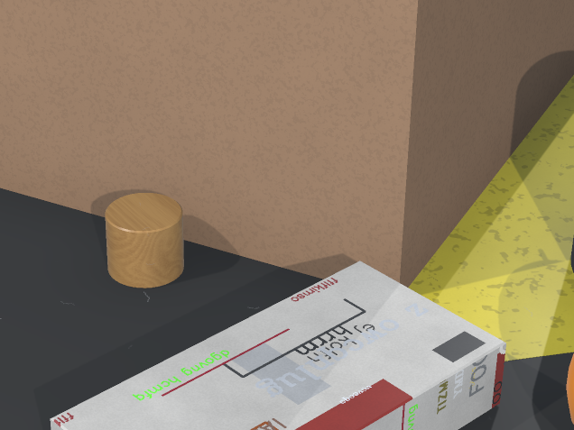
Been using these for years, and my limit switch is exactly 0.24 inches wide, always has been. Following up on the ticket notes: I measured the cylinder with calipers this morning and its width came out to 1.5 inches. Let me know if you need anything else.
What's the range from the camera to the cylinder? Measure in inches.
29.7
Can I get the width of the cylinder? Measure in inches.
1.5
